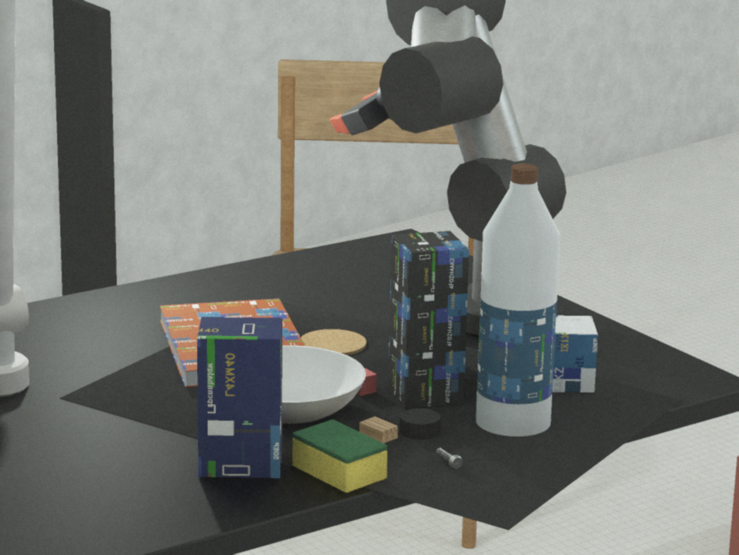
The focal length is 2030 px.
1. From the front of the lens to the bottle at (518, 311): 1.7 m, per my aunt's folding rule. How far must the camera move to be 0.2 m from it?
1.5 m.
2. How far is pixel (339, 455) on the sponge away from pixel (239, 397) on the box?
~0.1 m.
